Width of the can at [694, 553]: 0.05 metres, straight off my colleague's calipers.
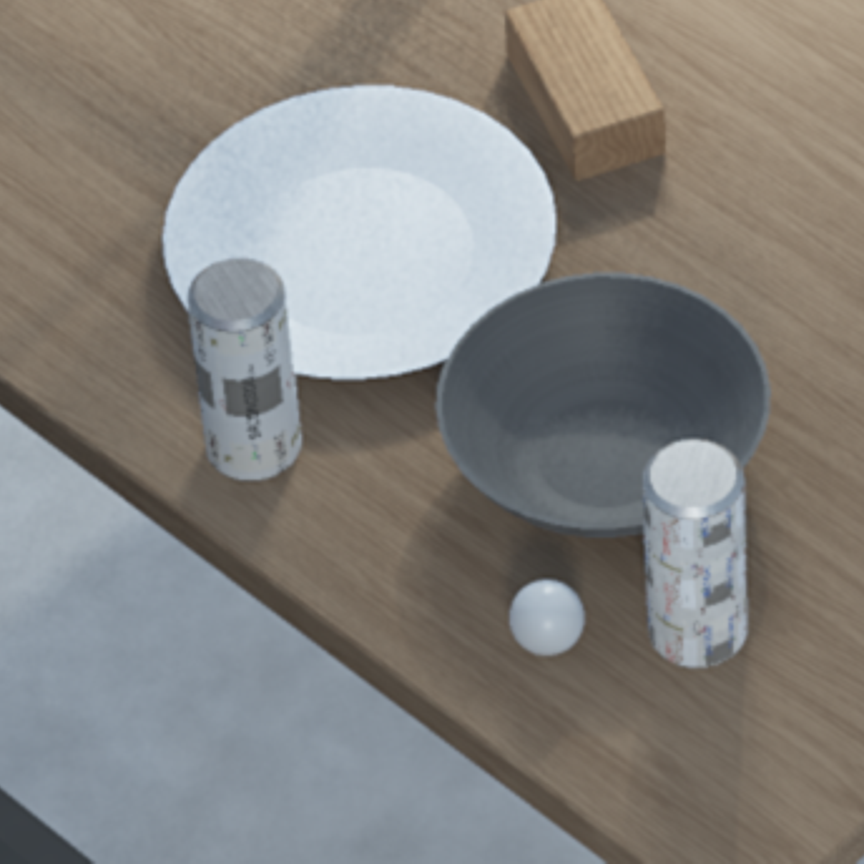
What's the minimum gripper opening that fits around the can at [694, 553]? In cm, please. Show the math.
Actual size ≈ 5.0 cm (as stated)
No estimate is needed, so the answer is 5.0 cm.
